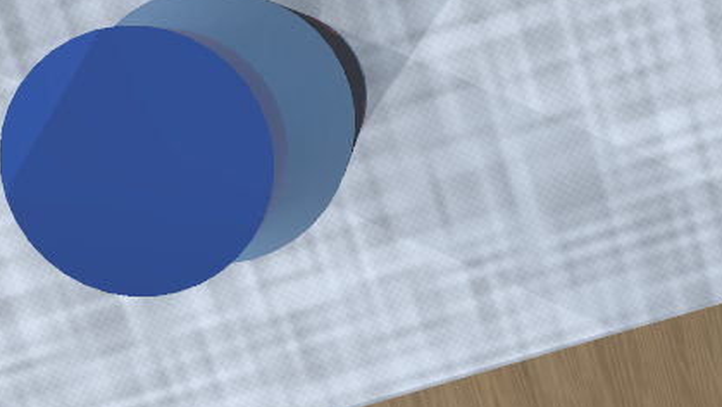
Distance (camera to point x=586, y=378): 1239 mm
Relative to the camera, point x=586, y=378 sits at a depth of 1239 mm.
